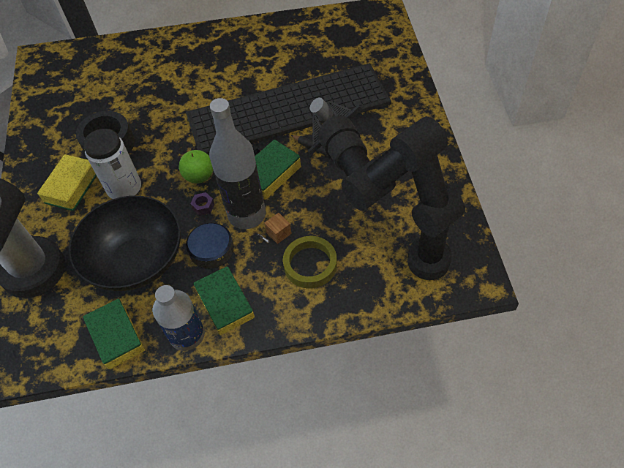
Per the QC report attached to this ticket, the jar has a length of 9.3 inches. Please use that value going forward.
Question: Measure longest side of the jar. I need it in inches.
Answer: 9.3

